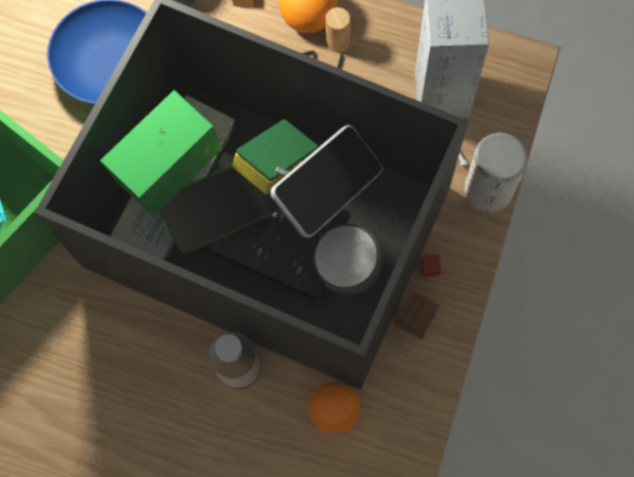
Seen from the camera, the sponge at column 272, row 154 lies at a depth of 1.234 m.
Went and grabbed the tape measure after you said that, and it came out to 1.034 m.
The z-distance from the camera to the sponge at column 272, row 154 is 1.034 m.
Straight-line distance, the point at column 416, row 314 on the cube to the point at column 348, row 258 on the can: 0.096 m.
